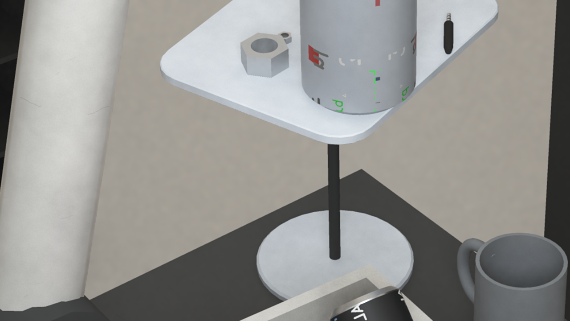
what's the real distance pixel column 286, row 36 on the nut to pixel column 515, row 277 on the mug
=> ~0.26 meters.
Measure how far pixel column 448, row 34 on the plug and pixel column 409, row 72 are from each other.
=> ~0.09 meters.
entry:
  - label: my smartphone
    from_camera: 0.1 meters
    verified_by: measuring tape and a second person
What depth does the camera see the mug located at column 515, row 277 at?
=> ~1.79 meters.
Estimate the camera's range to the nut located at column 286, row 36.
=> ~1.75 meters.
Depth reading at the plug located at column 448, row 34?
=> ~1.73 meters.
